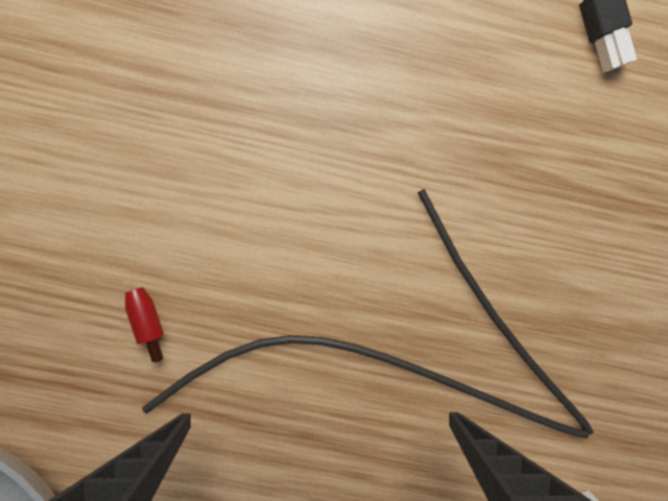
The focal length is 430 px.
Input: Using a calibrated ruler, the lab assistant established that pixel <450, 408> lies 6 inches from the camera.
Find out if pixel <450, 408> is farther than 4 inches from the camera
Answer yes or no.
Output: yes
